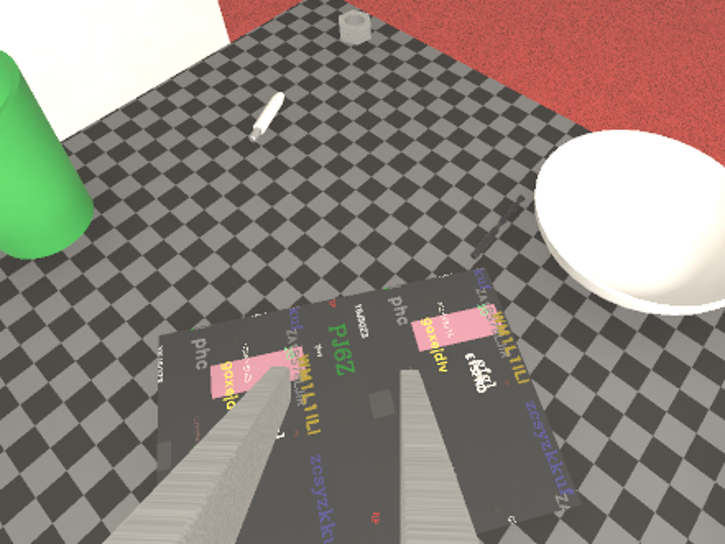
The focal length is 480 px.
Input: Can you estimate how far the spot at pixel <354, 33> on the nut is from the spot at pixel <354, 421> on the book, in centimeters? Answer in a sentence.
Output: It's about 31 centimetres.
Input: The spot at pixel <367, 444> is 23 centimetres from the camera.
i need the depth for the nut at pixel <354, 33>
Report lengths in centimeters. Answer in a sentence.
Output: The camera is 39 centimetres from the nut at pixel <354, 33>.
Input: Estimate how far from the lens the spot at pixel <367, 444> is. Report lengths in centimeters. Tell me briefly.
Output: 23 centimetres, going by the figure you gave.
